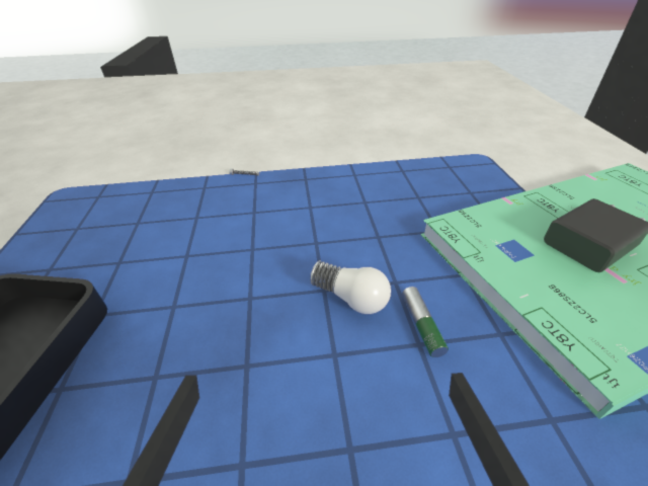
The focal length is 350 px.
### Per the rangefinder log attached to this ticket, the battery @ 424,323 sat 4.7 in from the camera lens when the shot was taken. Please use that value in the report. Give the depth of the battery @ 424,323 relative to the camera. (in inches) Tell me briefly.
4.7 in from the camera.

